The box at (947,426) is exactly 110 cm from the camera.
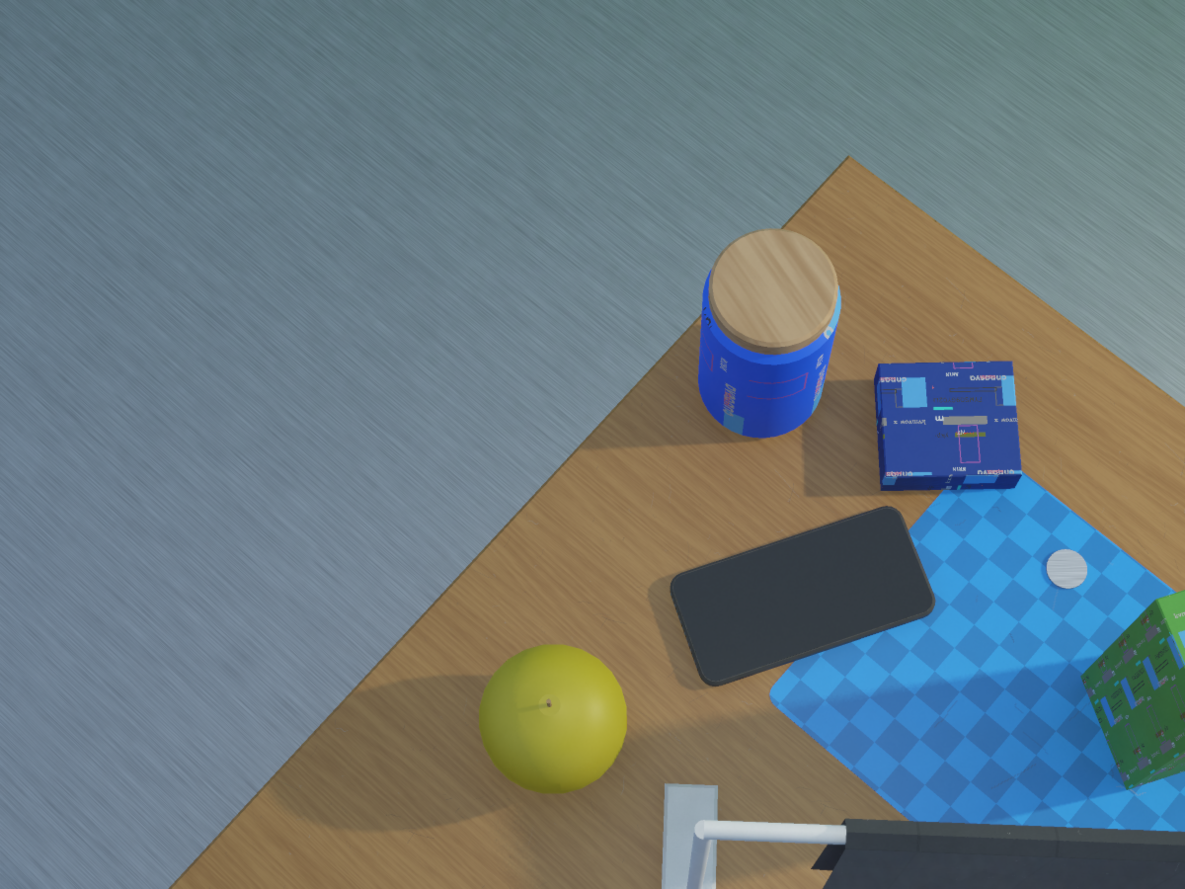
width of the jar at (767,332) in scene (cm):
6.9
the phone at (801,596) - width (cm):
6.7
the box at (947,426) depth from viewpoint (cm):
110
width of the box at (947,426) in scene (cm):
7.9
